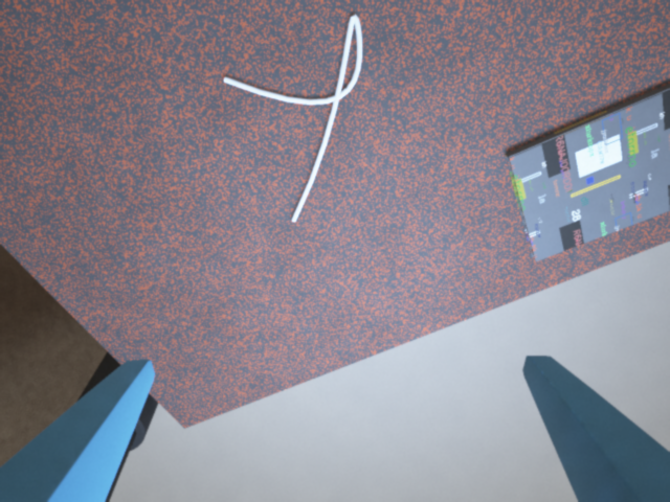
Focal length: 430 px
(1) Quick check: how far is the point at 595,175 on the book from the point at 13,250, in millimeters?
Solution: 548
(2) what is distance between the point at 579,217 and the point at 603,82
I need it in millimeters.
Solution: 120
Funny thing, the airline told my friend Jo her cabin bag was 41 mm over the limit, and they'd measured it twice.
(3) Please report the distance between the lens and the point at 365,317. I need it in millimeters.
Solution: 464
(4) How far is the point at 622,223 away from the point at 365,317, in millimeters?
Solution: 269
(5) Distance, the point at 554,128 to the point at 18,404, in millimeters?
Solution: 718
